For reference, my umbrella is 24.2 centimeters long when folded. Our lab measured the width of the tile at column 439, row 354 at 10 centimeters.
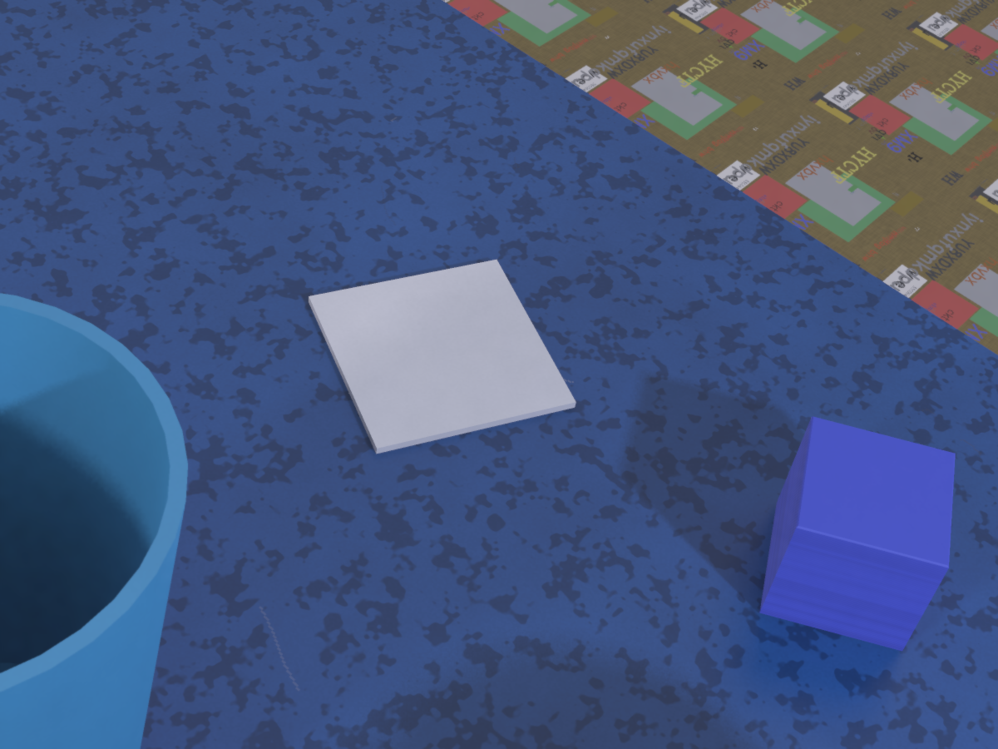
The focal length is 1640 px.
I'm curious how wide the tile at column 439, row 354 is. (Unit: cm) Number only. 10
